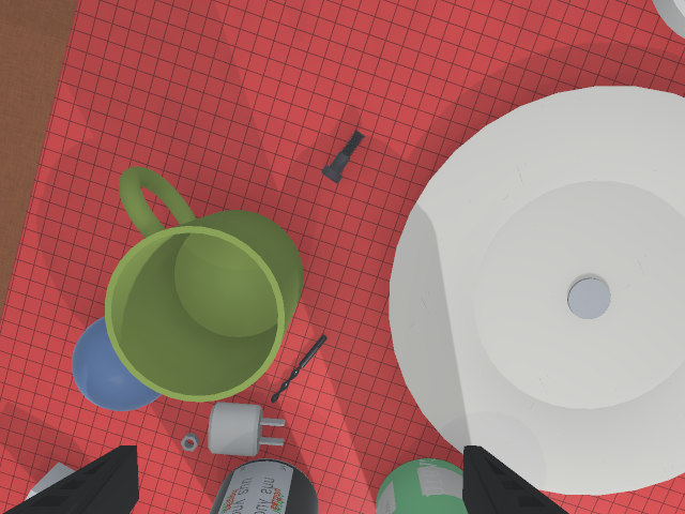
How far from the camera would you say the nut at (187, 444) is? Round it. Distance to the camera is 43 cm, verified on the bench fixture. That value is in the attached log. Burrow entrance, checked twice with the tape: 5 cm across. 43 cm
